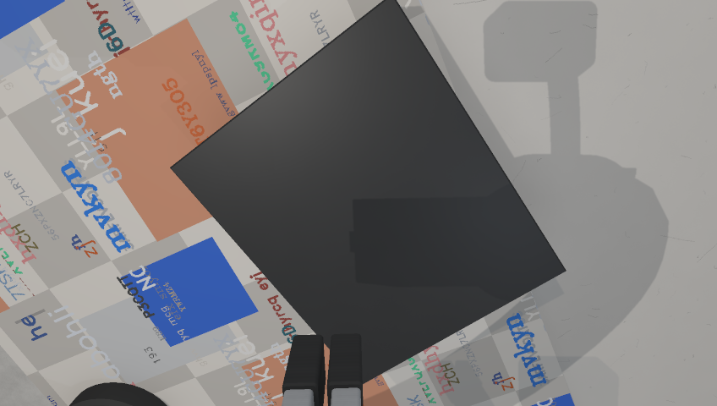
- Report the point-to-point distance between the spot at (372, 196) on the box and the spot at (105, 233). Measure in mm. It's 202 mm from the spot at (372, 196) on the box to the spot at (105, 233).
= 202
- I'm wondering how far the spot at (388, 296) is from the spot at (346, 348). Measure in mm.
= 121
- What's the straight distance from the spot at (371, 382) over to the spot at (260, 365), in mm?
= 87
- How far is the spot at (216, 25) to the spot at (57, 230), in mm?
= 182
